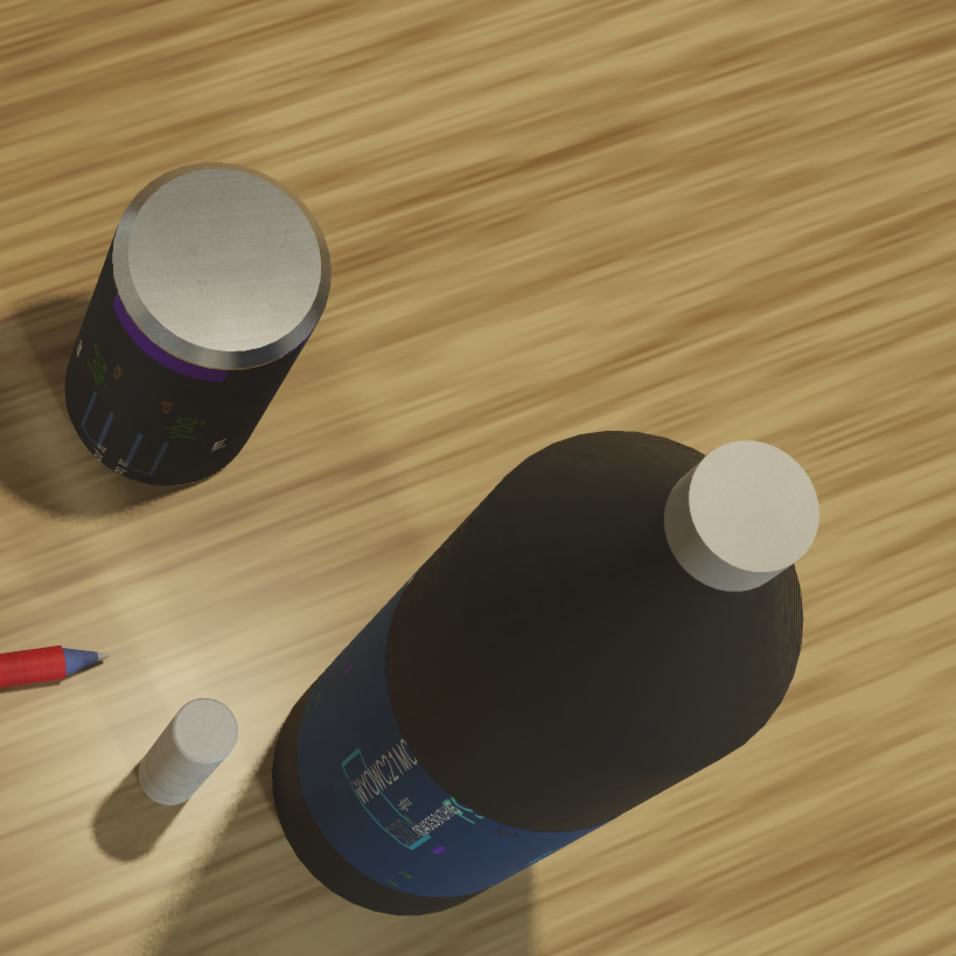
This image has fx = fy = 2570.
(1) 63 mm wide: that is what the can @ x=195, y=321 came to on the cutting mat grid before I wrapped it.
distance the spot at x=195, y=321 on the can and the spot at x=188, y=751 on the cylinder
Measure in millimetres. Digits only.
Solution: 129
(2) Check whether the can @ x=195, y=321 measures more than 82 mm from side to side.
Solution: no
